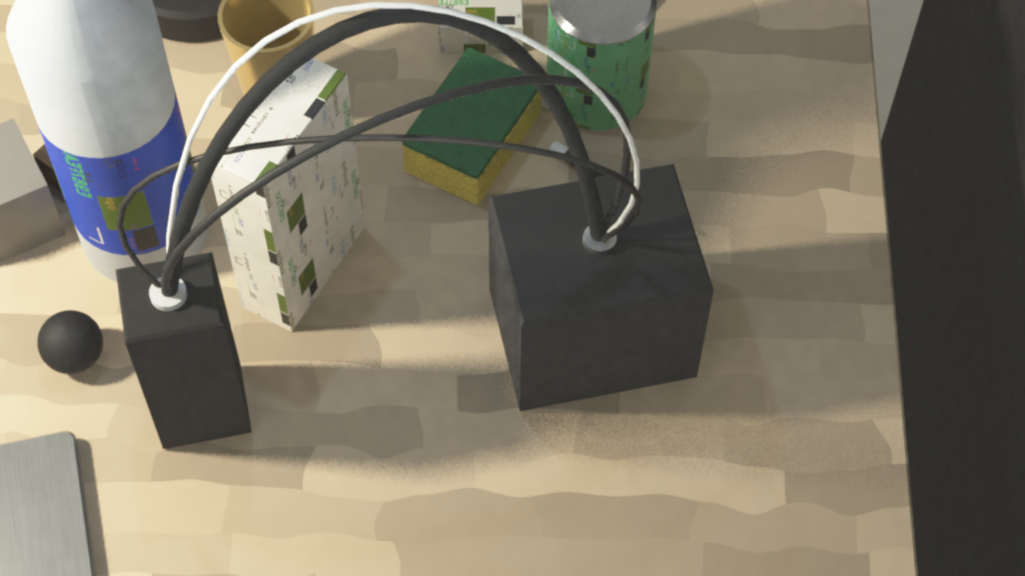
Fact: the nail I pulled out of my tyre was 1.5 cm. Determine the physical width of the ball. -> 4.2 cm.
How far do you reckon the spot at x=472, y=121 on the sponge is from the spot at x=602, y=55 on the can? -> 10.6 cm.
